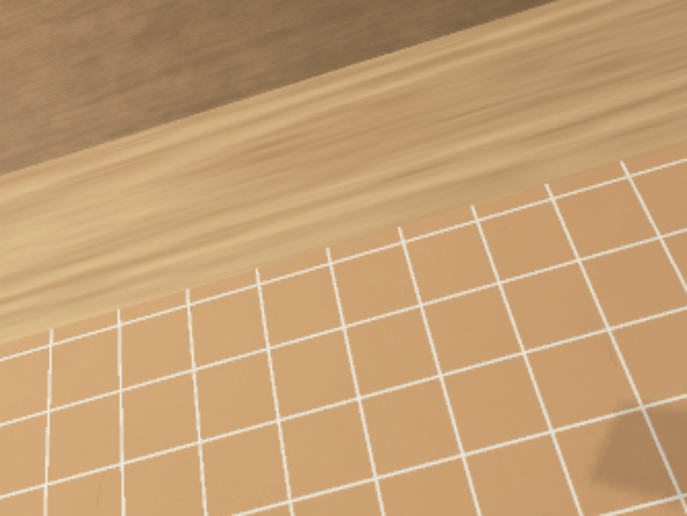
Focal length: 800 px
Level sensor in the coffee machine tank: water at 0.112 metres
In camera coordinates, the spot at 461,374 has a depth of 0.242 metres.
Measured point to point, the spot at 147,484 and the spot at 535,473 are 0.117 metres apart.
